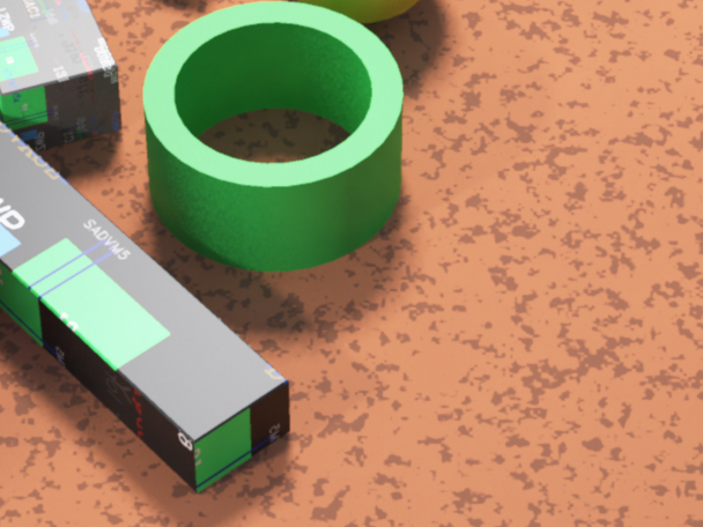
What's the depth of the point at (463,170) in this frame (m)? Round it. Depth: 1.3 m.
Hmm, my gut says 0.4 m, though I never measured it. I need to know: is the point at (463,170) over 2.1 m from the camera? no
